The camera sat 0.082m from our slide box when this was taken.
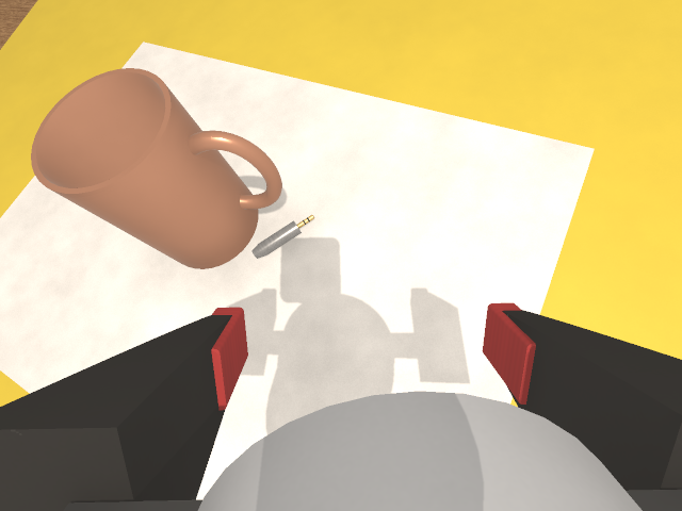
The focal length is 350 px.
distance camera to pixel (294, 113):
0.305m
